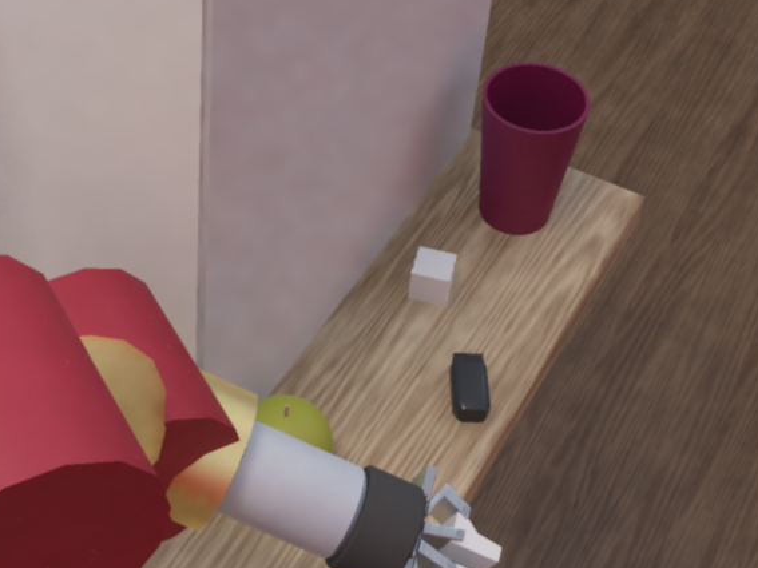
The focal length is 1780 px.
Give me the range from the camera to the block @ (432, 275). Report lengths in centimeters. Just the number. 125.8
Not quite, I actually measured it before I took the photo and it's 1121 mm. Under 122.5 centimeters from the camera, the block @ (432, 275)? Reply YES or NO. YES.
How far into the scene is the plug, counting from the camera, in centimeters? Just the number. 106.7
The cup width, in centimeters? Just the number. 5.8
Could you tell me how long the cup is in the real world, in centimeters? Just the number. 11.3
